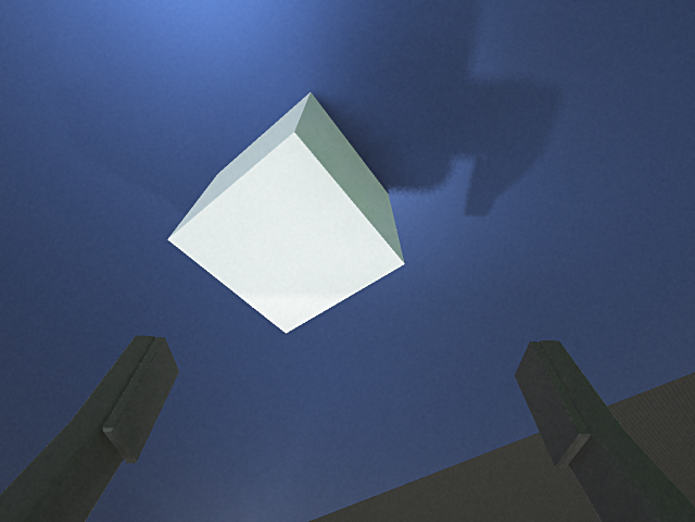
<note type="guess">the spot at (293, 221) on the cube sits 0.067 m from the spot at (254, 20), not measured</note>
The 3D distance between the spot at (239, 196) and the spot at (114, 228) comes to 0.088 m.
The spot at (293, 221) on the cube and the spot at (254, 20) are 0.062 m apart.
